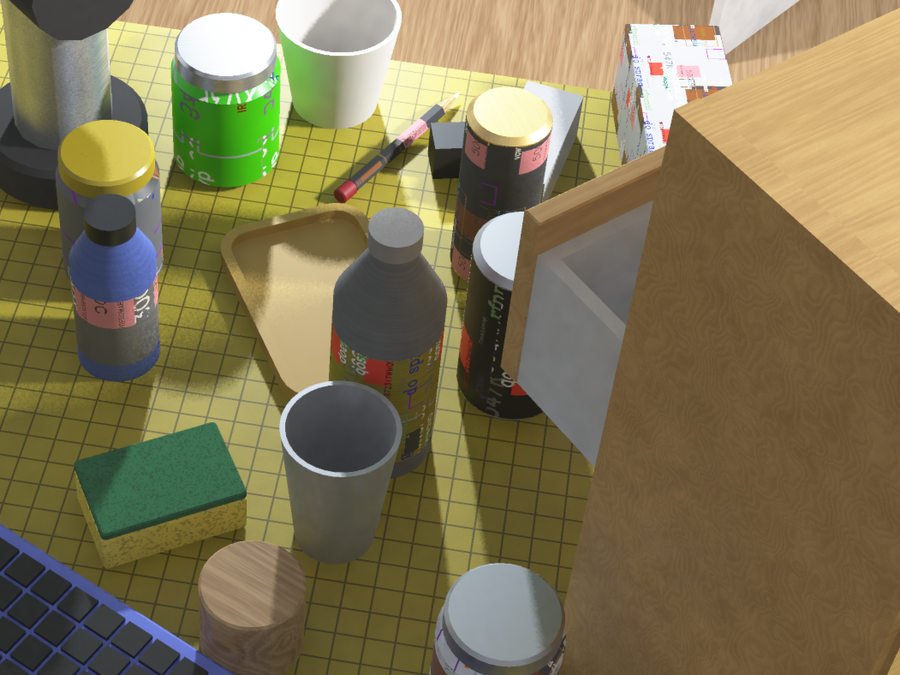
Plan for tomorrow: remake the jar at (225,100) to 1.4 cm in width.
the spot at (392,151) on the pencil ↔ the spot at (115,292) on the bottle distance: 27.3 cm
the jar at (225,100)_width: 7 cm
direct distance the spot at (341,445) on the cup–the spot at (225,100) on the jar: 26.4 cm
